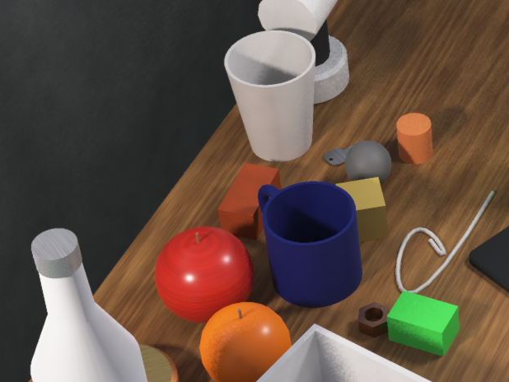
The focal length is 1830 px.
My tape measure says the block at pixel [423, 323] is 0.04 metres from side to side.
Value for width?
0.04 metres.

